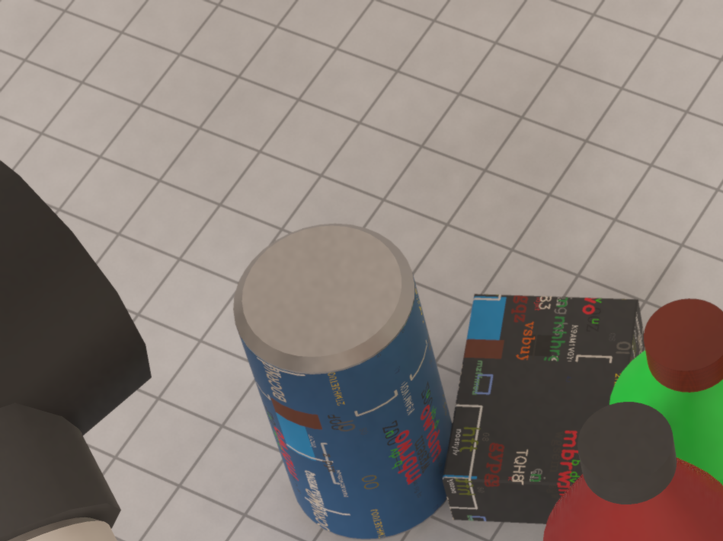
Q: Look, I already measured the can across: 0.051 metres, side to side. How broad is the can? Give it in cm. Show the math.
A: True size ≈ 5.1 cm (as stated)
Answer: 5.1 cm
